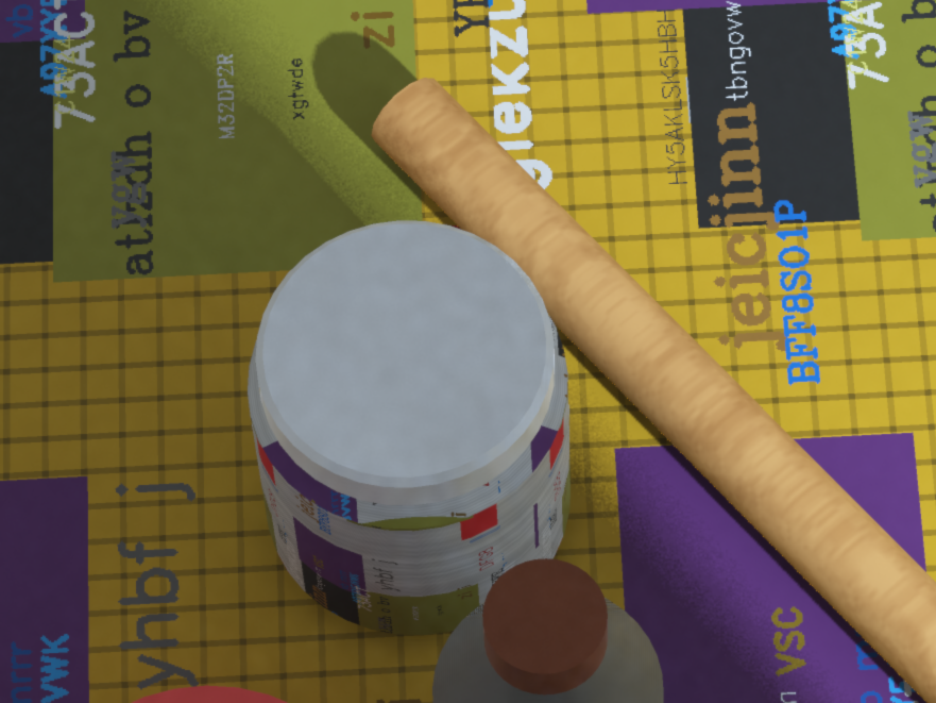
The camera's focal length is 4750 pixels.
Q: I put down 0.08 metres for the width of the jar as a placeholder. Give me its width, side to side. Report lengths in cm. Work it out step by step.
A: Depth ≈ 124.4 cm
Endpoints: (256, 449), (567, 405)
Span in pixels = √((567 - 256)² + (449 - 405)²) = 314 px
Real span = depth · span in pixels / focal length = 124.4 · 314 / 4750 = 8.2 cm
